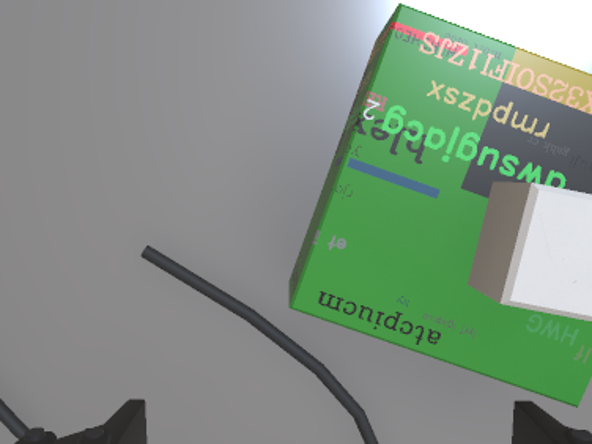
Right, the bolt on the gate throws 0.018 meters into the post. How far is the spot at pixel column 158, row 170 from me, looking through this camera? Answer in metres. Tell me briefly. 0.172 meters from the camera.
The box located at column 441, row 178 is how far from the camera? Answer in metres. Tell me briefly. 0.137 meters from the camera.
